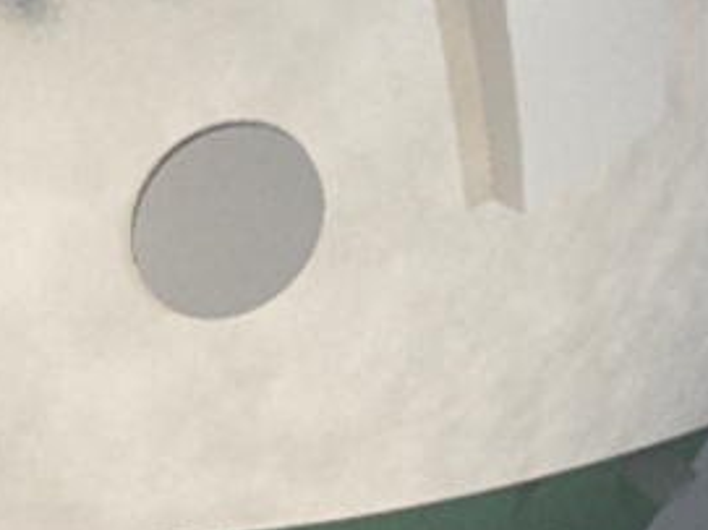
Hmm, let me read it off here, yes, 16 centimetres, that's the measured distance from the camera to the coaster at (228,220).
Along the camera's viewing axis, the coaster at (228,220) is 16 centimetres out.
